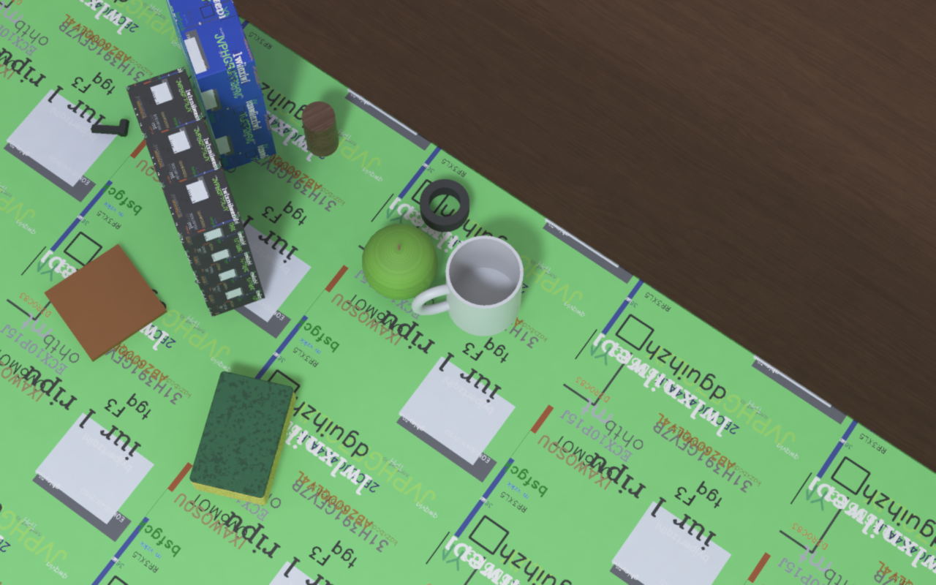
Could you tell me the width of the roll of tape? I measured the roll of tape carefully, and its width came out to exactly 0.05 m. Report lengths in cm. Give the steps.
True size = 5.0 cm (from the question)
Answer: 5.0 cm
